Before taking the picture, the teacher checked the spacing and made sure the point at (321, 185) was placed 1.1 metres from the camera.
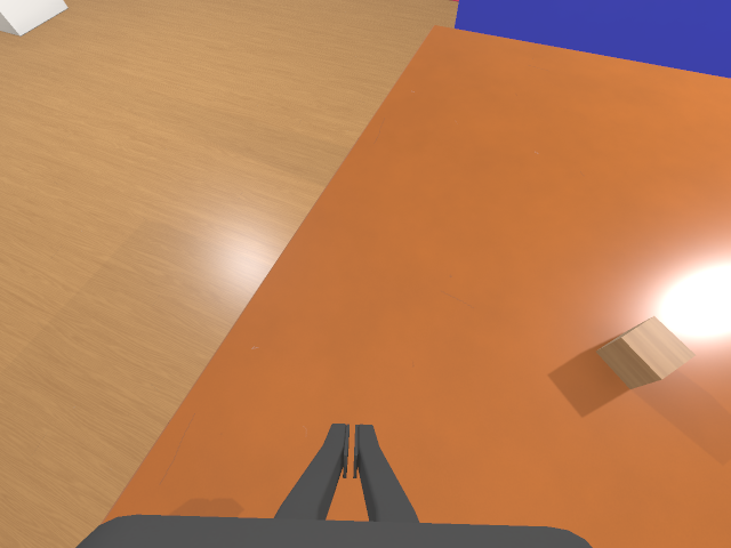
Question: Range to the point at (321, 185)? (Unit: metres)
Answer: 1.1 metres

